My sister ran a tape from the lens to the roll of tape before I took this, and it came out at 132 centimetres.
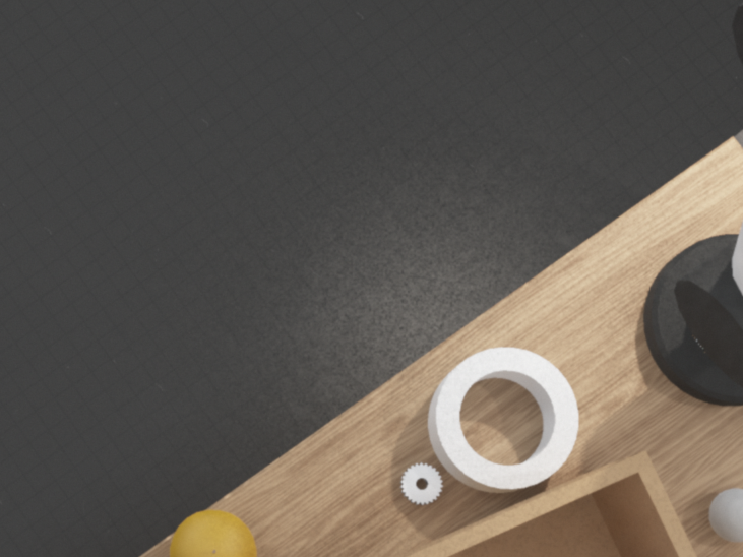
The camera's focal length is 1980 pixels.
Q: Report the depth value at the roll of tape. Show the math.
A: Depth = 132.0 cm (as stated)
So the depth is 132.0 cm.
